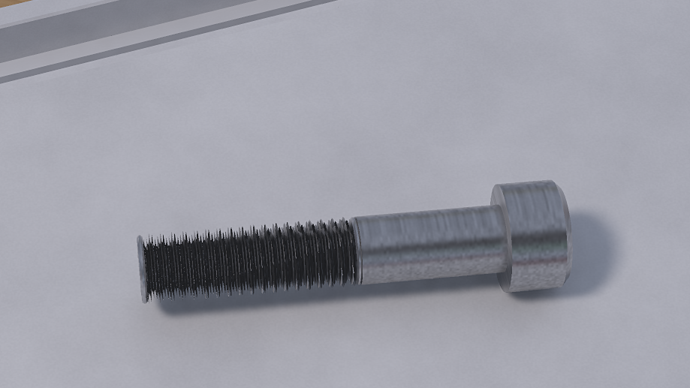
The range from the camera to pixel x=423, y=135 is 62.8 centimeters.
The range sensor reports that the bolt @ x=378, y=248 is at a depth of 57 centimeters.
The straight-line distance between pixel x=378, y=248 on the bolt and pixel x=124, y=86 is 11.8 centimeters.
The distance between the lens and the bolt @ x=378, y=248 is 57 centimeters.
